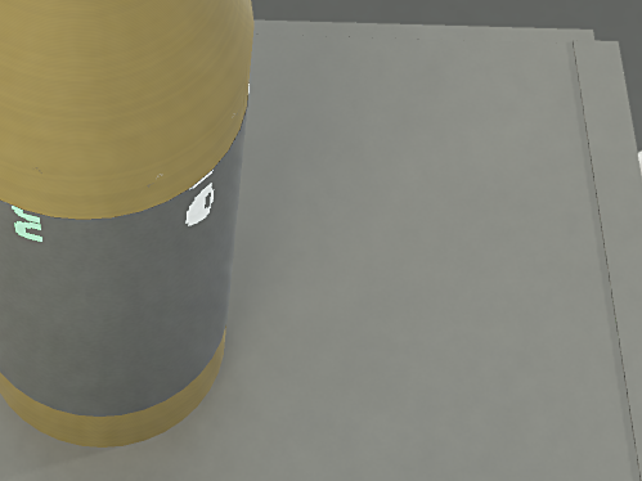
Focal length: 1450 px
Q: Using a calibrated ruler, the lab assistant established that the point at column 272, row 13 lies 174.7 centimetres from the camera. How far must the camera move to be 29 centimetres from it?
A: 145.7 centimetres
